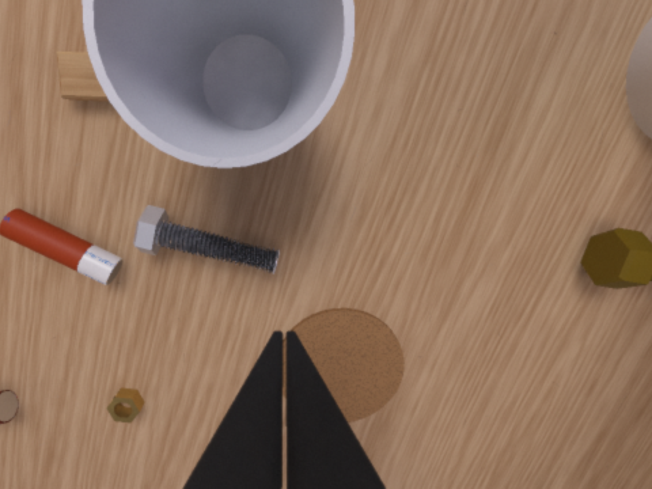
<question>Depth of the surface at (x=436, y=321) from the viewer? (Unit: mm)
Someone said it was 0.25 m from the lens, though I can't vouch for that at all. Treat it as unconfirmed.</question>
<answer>approximately 256 mm</answer>
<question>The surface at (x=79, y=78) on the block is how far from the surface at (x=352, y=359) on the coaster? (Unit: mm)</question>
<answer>approximately 230 mm</answer>
